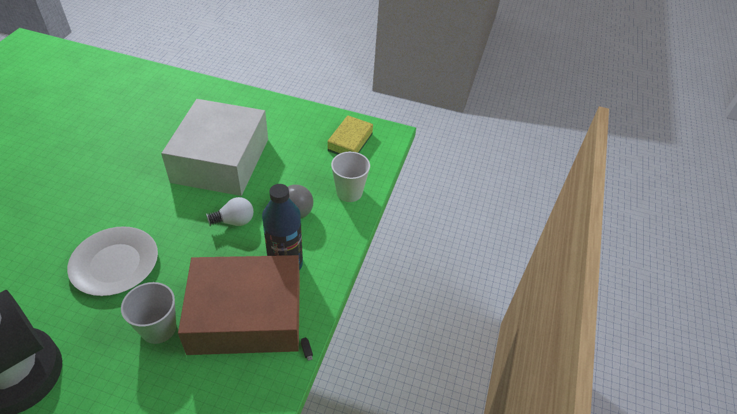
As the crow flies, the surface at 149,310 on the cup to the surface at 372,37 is 2.15 m.
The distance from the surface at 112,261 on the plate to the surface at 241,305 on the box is 0.287 m.
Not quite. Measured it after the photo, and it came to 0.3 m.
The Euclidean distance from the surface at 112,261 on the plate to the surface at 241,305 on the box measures 0.3 m.
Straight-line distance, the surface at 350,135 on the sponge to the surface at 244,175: 0.256 m.
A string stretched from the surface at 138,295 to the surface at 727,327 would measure 1.843 m.
